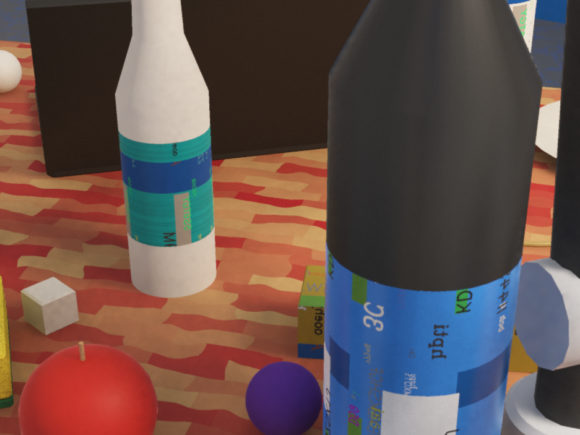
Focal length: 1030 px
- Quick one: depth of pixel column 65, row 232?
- Close to 795 mm.
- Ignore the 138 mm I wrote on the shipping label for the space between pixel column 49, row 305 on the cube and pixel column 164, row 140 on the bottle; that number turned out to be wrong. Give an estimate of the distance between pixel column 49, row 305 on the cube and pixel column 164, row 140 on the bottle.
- My estimate is 129 mm.
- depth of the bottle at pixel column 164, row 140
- Around 656 mm.
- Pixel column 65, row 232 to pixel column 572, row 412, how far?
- I get 425 mm.
